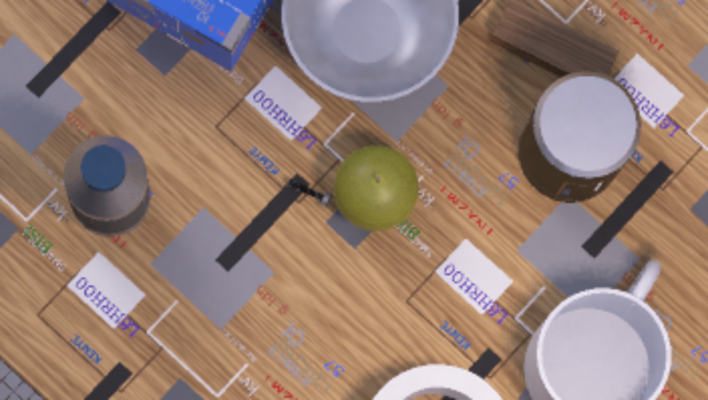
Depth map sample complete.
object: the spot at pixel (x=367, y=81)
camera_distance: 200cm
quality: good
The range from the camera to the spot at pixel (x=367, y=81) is 200cm.
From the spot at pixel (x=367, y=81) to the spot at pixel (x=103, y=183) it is 23cm.
